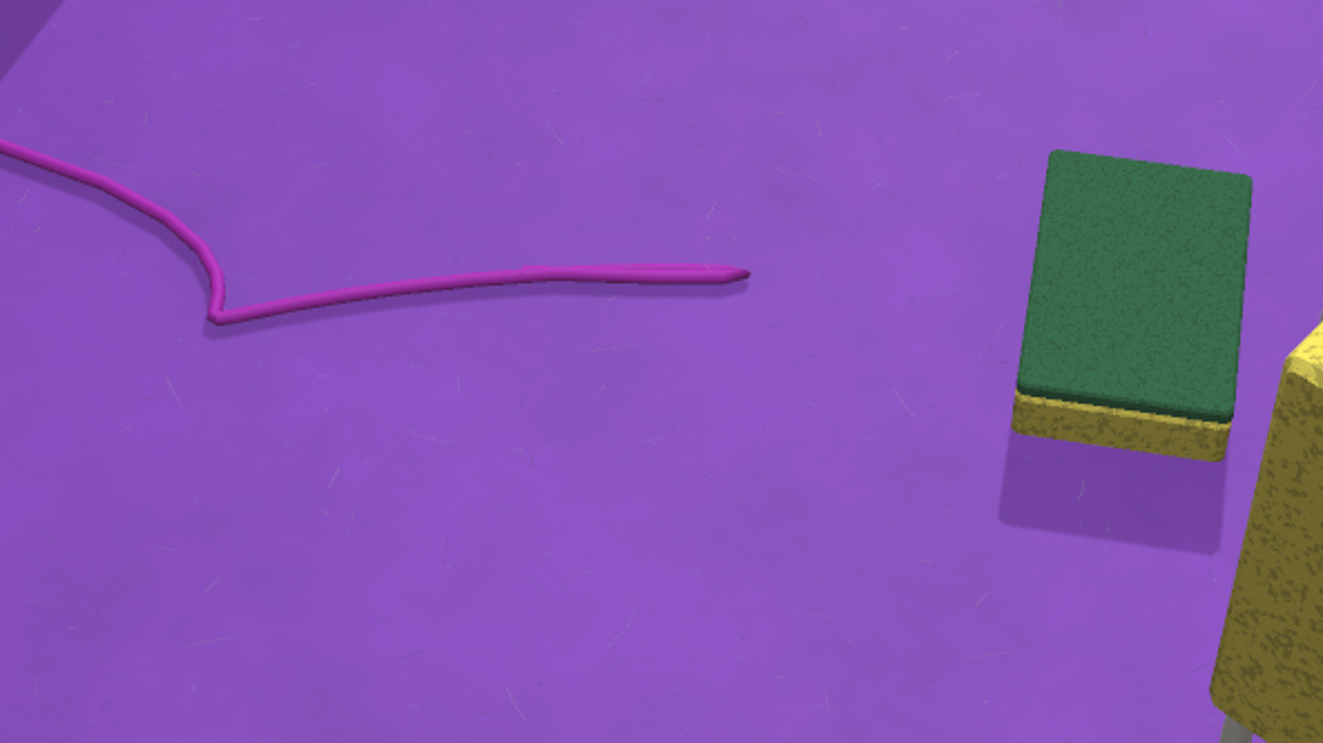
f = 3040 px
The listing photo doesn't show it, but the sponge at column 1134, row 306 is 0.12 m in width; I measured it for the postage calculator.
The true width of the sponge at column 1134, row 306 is 0.12 m.
